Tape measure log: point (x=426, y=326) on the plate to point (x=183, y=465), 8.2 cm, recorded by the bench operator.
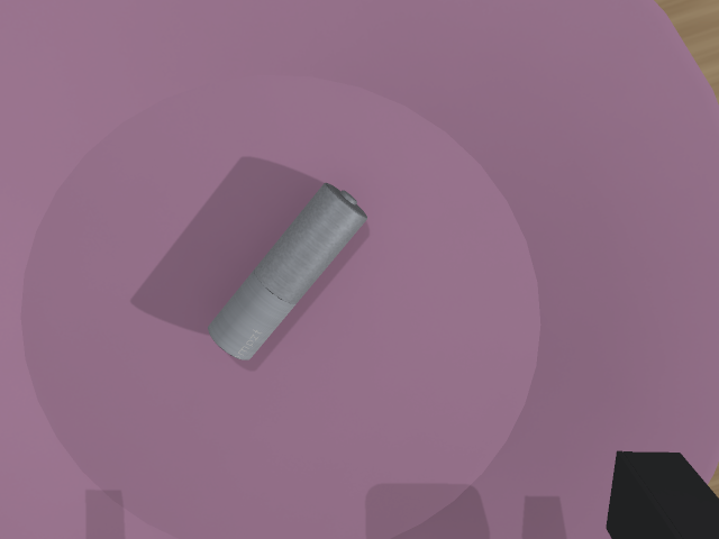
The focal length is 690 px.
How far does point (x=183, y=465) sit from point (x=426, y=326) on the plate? The answer is 8.2 cm.
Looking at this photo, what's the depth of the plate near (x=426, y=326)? 19.4 cm.
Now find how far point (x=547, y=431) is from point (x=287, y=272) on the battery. 9.1 cm
